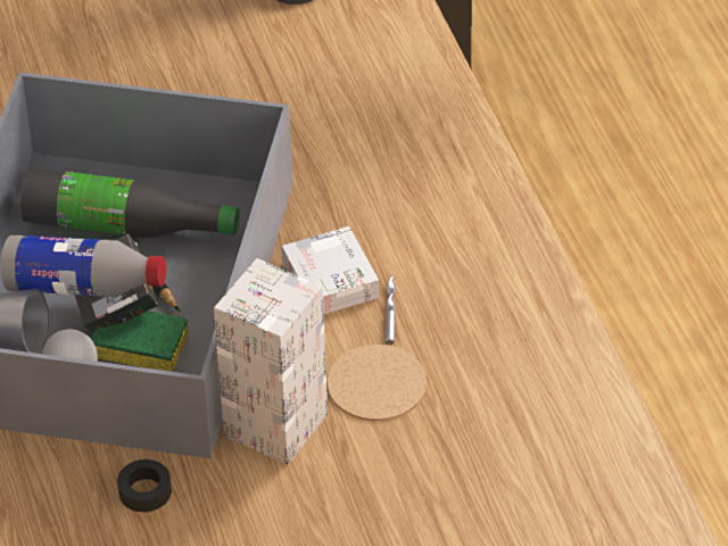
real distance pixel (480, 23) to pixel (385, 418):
187 cm.
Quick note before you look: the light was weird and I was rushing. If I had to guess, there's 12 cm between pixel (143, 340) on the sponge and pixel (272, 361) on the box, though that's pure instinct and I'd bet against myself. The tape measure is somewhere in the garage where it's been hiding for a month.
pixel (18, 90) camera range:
321 cm.
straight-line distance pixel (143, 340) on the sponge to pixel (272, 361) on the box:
23 cm.
